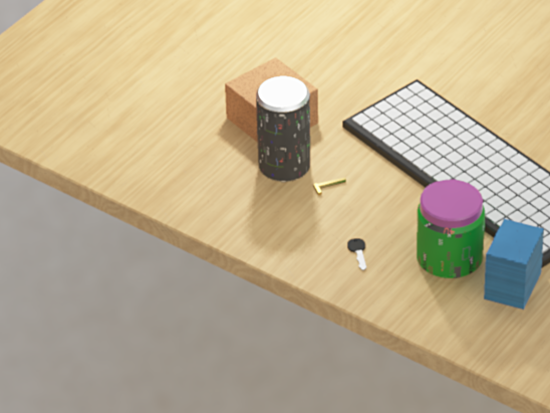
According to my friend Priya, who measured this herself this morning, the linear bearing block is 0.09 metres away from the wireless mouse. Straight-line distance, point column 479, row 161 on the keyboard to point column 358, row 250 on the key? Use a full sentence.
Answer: The 3D distance between point column 479, row 161 on the keyboard and point column 358, row 250 on the key comes to 0.21 metres.
